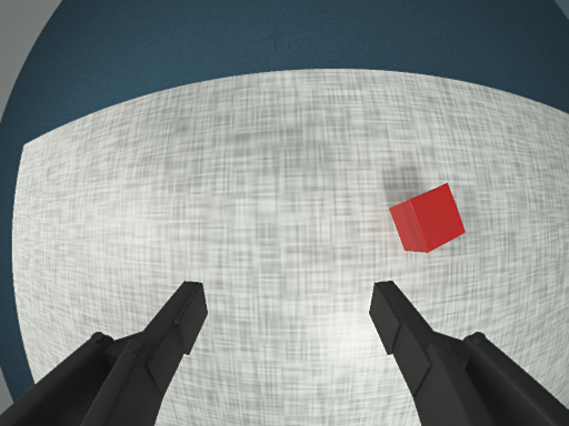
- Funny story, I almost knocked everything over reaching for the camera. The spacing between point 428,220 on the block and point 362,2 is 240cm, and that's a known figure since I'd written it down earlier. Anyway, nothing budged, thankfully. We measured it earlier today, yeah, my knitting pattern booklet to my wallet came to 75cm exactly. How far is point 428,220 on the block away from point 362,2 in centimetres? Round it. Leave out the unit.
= 240
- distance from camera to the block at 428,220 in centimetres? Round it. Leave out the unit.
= 21
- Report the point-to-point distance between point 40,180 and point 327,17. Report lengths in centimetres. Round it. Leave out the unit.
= 217
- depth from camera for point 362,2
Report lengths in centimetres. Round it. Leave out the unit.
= 158
